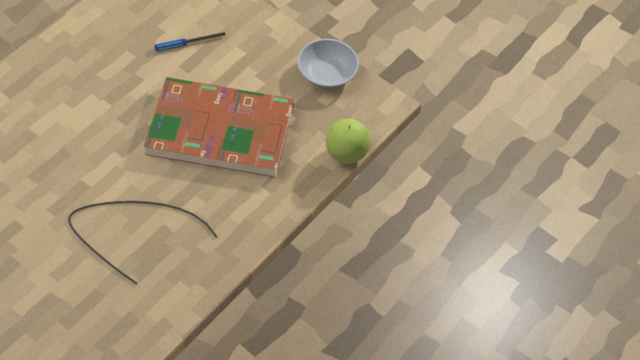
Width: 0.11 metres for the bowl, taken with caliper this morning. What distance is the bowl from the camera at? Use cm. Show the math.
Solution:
Actual span ≈ 11.0 cm (given)
Endpoints: (297, 63), (358, 63)
Span in the image = 358 − 297 = 61 px
Focal length ≈ 1170 px
Distance = focal length × actual span ÷ span in the image = 1170 × 11.0 ÷ 61 = 211.0 cm
